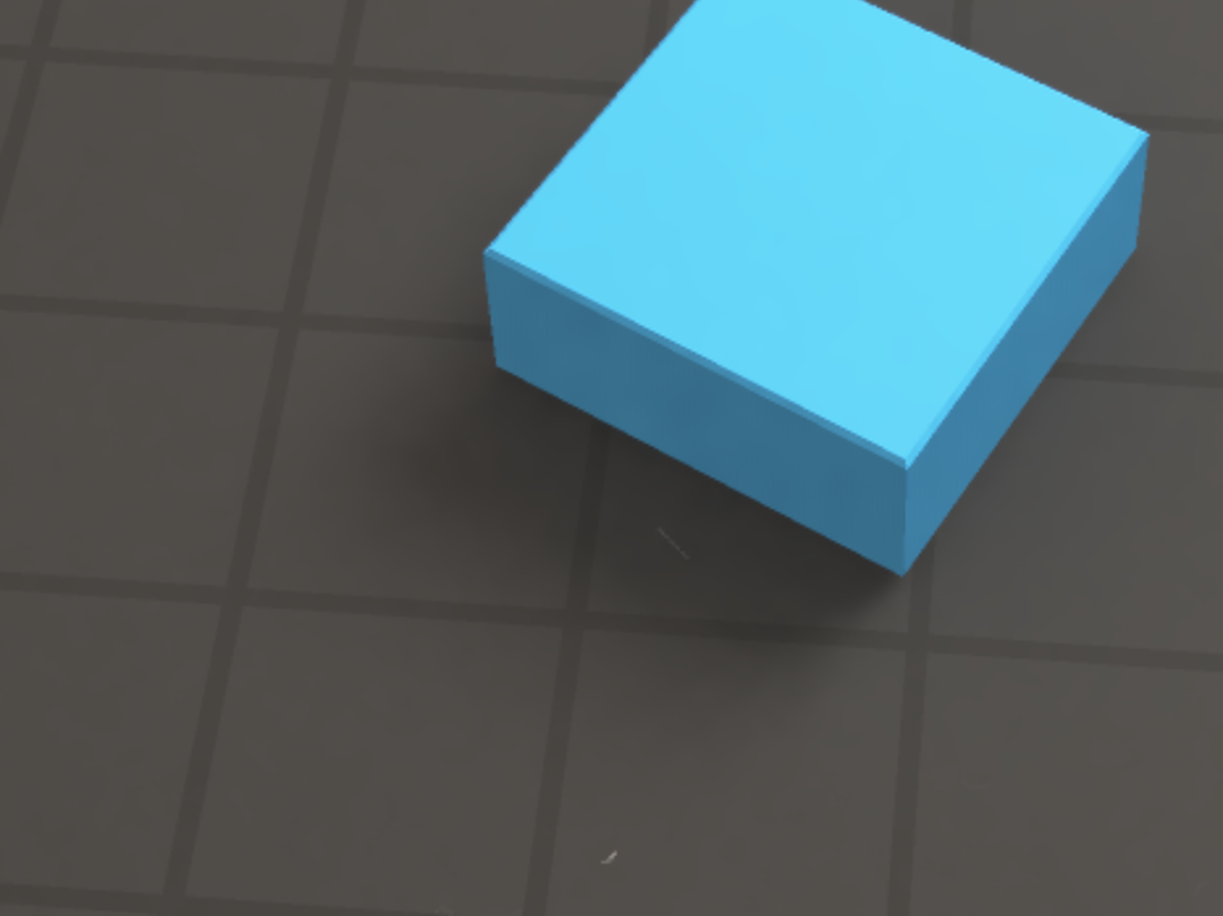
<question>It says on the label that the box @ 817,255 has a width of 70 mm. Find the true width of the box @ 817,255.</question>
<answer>70 mm</answer>
